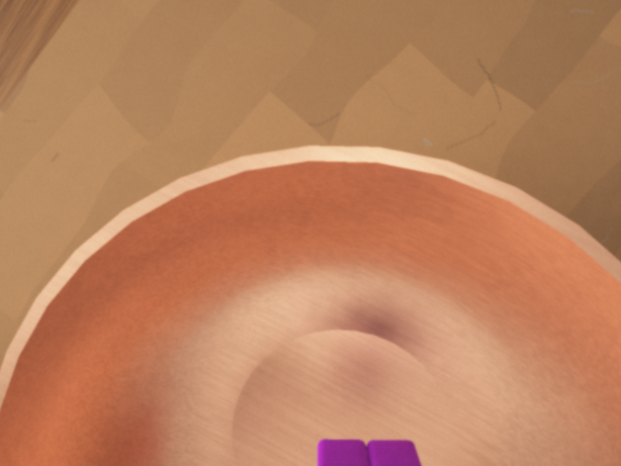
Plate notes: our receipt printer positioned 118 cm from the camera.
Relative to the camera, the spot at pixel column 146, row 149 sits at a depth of 16.5 cm.
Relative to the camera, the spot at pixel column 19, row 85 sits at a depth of 16.8 cm.
